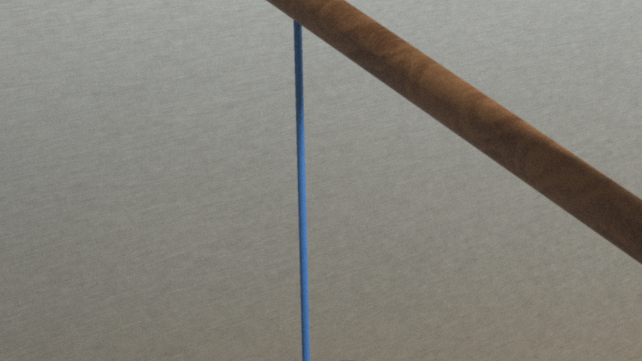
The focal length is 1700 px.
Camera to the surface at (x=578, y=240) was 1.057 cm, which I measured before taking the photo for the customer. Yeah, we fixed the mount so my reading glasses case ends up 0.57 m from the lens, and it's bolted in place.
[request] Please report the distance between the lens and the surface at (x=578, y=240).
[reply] 1.057 cm can't be right. It looks like about 1.057 m.
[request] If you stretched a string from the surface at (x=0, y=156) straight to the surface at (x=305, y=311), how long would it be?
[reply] Close to 0.315 m.
